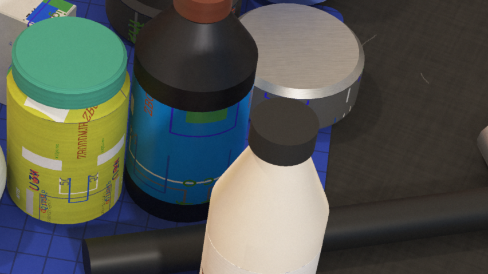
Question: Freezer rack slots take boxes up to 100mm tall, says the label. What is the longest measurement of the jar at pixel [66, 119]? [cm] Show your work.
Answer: Distance from the camera: about 82.2 cm
Endpoints: (68, 16), (68, 223)
Apparent size = 223 - 16 = 207 px
Focal length: about 1540 px
Physical size = distance from the camera * apparent size / focal length = 82.2 * 207 / 1540 = 11.0 cm
